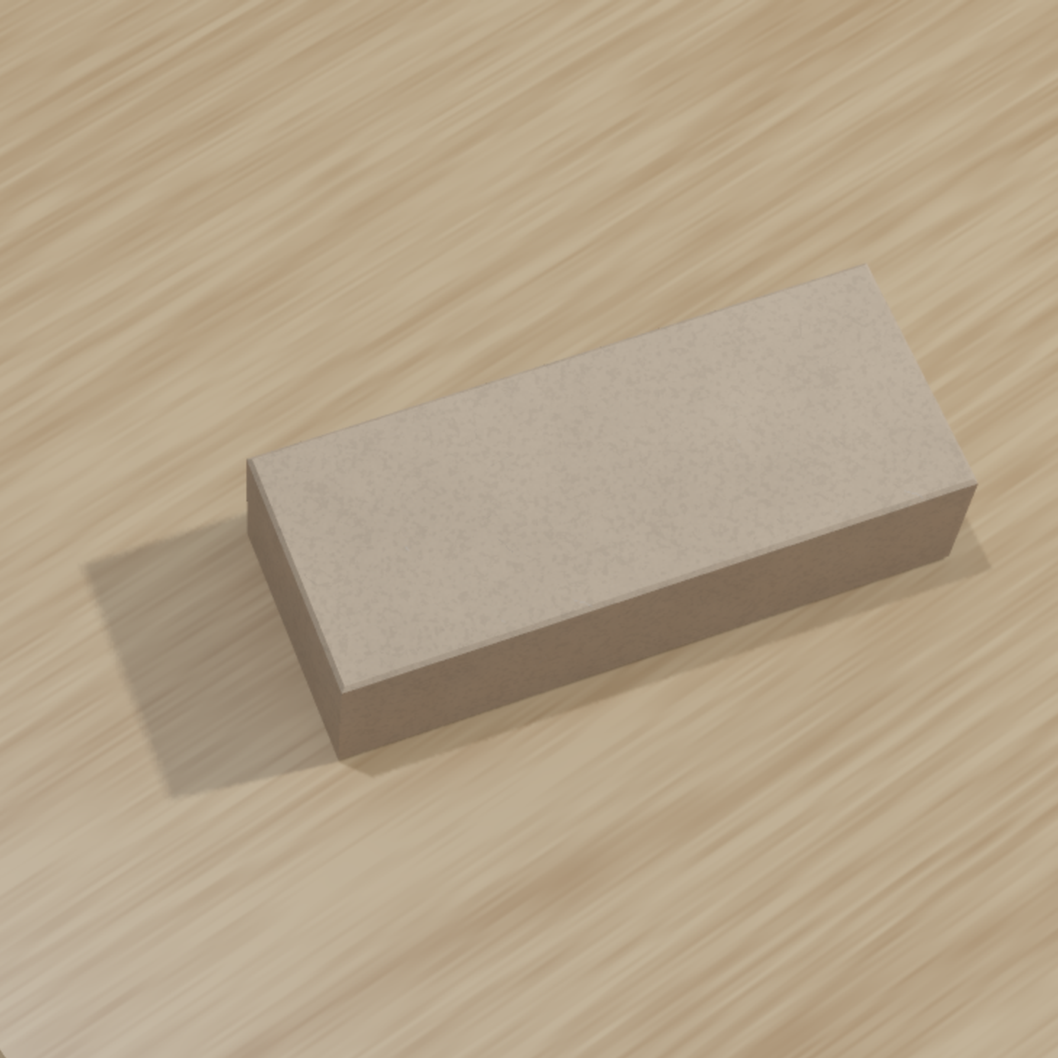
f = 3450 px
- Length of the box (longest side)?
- 12.2 centimeters.
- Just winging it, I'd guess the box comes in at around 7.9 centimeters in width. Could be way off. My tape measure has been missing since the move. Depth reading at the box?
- 60.2 centimeters.
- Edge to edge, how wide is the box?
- 5.5 centimeters.
